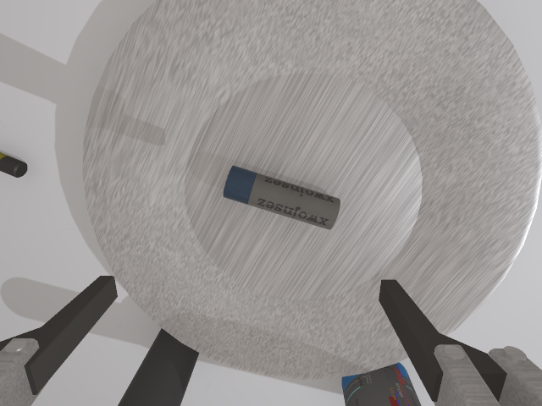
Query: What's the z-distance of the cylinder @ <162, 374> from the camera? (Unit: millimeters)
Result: 200 mm.
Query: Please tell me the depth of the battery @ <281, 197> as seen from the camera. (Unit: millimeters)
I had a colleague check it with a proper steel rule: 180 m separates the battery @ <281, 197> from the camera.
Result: I think there's been a mix-up: it looks like 184 mm, not 180 m.
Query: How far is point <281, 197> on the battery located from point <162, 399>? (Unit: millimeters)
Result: 142 mm.
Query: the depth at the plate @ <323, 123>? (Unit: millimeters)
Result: 189 mm.
